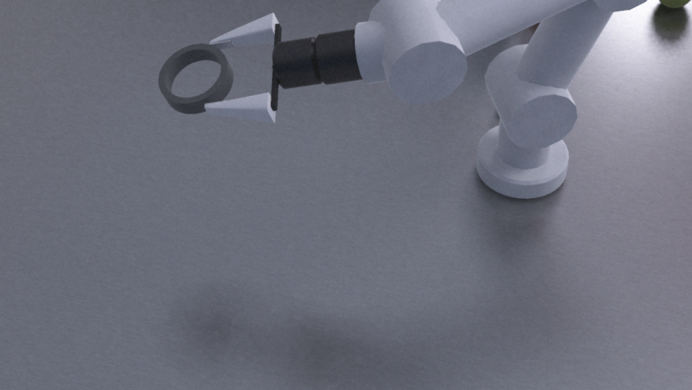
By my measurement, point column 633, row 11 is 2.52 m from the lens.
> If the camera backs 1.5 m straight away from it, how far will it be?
4.02 m
